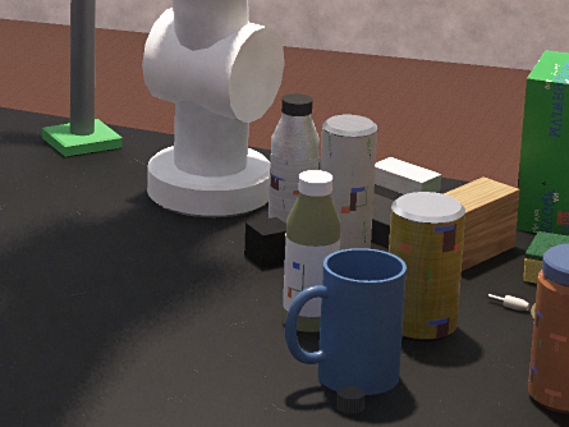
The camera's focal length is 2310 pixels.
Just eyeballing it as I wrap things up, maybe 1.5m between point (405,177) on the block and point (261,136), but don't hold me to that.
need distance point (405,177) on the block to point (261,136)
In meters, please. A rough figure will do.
2.6m
